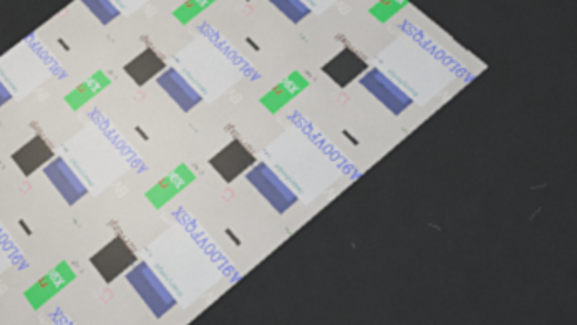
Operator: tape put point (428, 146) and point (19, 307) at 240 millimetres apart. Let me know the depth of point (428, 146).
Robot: About 350 millimetres
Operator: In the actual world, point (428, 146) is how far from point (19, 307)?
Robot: 240 millimetres
